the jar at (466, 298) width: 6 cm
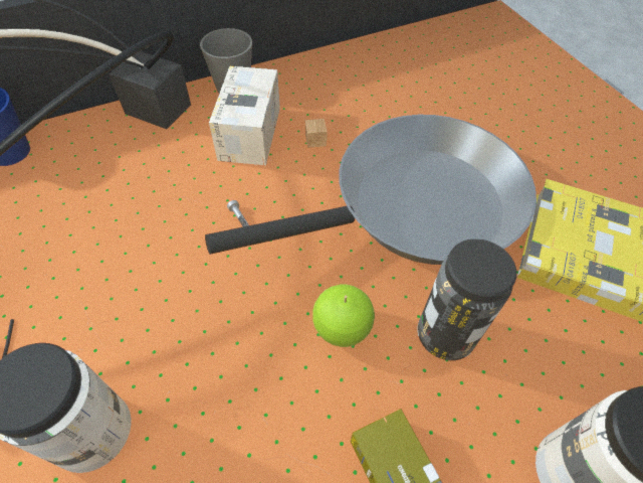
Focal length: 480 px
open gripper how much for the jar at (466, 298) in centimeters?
It's 6 cm.
